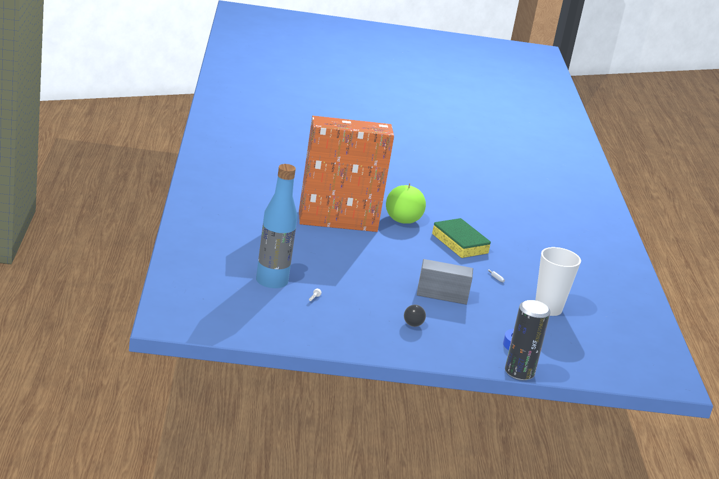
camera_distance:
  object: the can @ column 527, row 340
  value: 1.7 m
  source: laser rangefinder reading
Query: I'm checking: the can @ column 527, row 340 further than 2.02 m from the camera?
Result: no
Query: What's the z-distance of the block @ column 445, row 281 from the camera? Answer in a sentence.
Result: The camera is 1.87 m from the block @ column 445, row 281.
